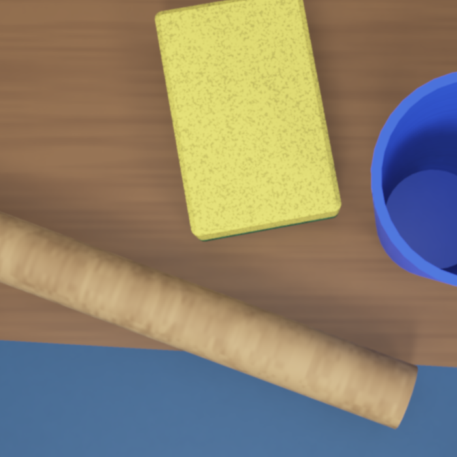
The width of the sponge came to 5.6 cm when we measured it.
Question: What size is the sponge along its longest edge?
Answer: 8.9 cm

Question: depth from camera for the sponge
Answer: 39.7 cm

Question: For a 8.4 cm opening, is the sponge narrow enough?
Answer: yes

